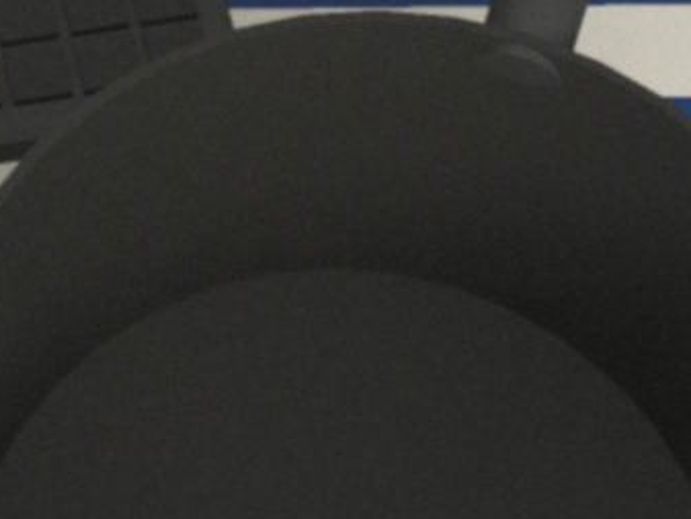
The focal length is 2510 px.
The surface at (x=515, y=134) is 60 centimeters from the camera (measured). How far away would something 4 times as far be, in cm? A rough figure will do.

That comes to 240 centimeters.

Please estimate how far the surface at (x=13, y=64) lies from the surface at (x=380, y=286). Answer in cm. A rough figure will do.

11 centimeters

